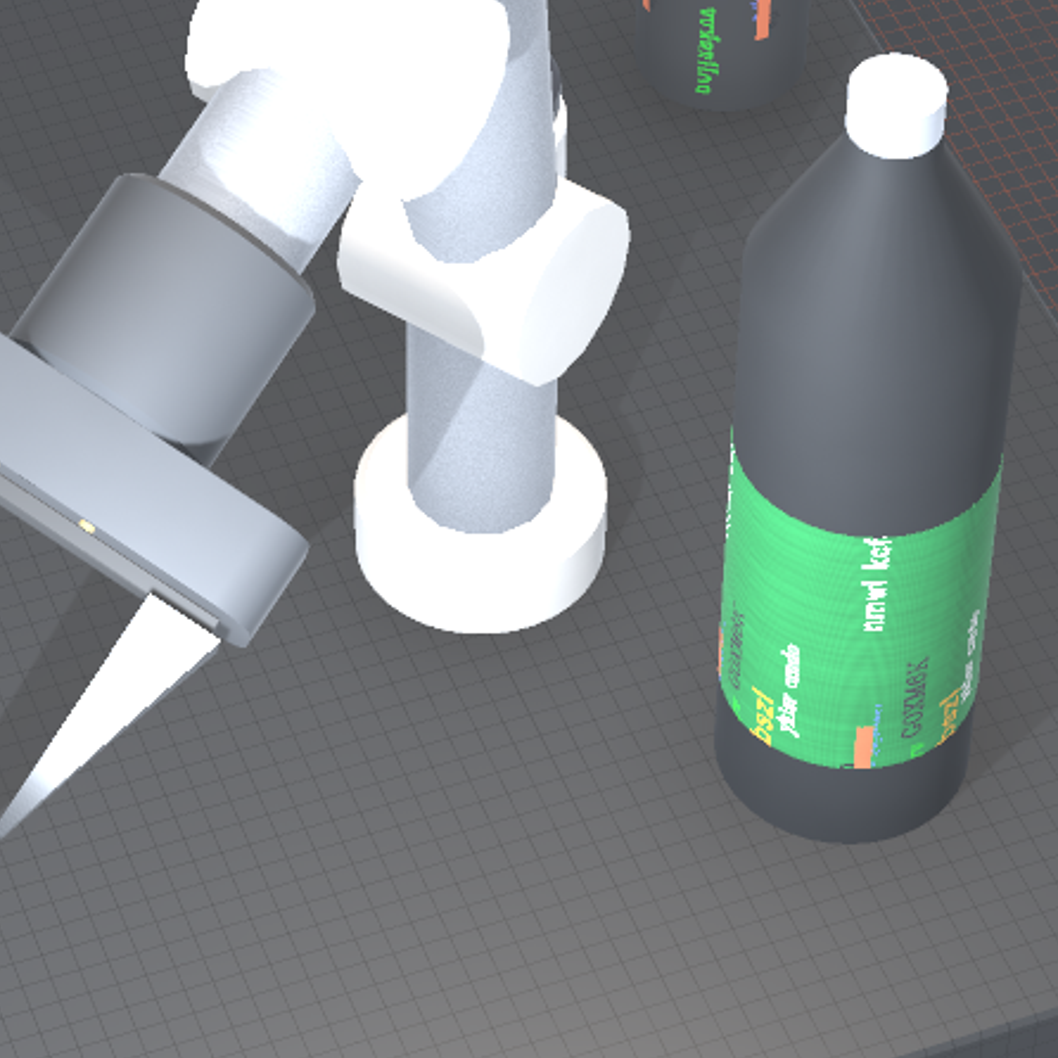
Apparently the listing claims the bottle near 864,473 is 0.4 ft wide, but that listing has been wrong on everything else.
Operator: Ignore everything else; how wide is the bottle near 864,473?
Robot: 0.3 ft.
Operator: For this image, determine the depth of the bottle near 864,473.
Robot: 5.5 ft.
